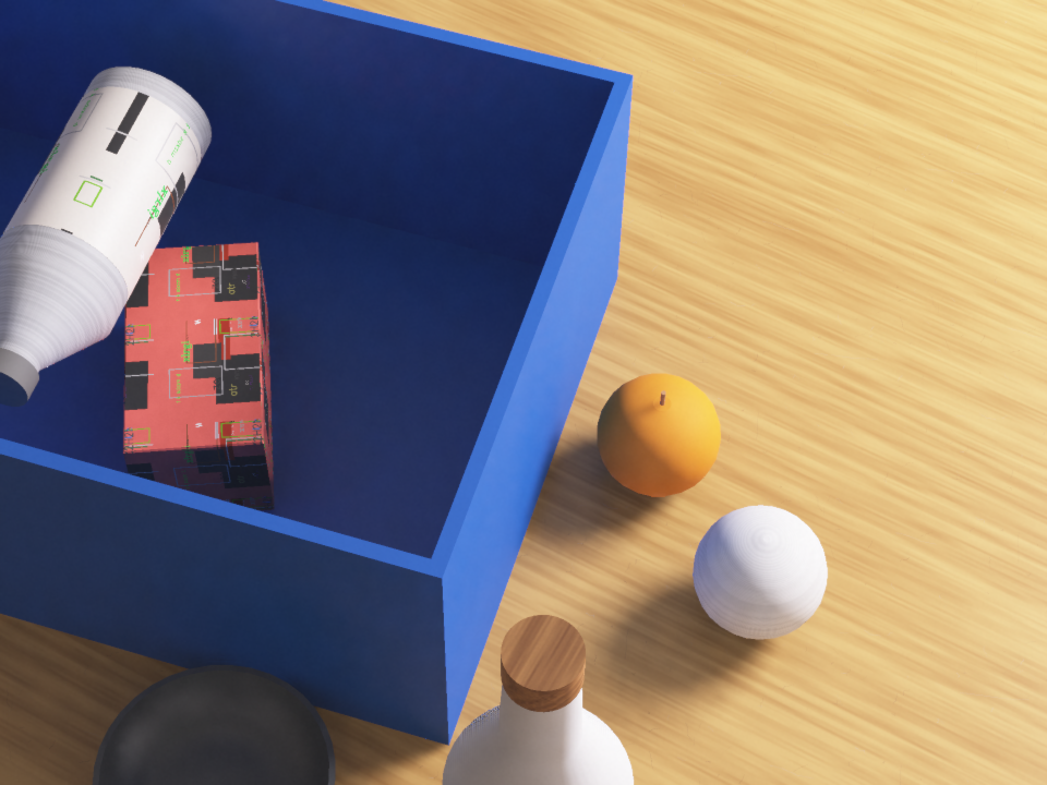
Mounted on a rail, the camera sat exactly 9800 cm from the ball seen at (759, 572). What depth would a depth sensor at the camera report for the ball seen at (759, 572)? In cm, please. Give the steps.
9800 cm can't be right, so I'll go by the picture.
Physical size ≈ 6.6 cm
Endpoints: (693, 572), (827, 572)
Size in the image = 827 - 693 = 134 px
Focal length ≈ 2210 px
Depth = focal length · physical size / size in the image = 2210 · 6.6 / 134 = 108.9 cm
